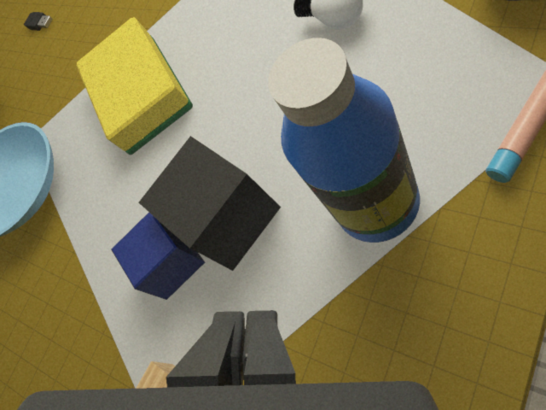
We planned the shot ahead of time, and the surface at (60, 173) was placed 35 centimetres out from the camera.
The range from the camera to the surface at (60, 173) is 35 centimetres.
